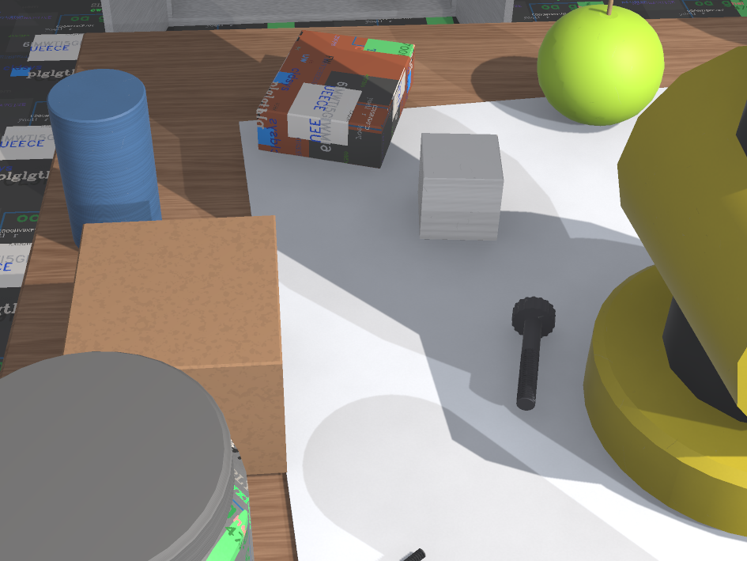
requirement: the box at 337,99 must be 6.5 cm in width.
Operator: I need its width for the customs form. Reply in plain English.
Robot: It's about 7.6 cm across.
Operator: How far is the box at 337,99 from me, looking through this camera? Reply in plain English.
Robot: Roughly 60.8 cm.
